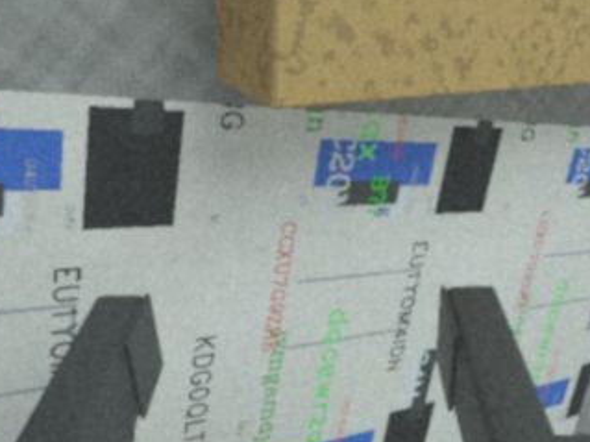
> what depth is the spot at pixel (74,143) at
6 inches.
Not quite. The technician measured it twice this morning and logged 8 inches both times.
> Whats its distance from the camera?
8 inches.
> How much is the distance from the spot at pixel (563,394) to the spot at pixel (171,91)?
14 inches.
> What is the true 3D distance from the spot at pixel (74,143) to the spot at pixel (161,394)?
5 inches.
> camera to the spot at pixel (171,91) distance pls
8 inches.
